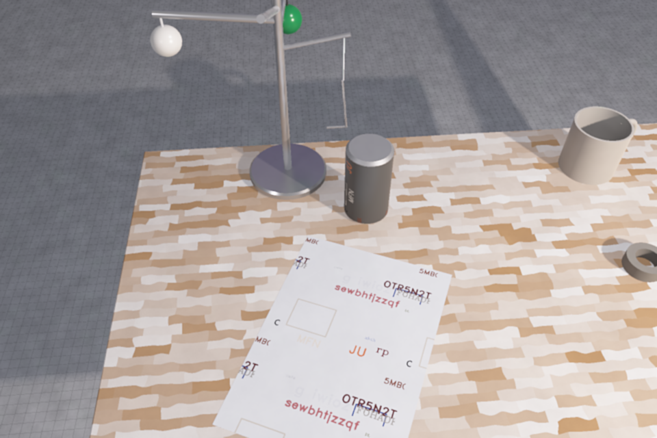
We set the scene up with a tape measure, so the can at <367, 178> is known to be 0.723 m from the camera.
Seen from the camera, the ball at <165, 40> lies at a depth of 0.685 m.
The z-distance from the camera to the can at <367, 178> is 0.723 m.
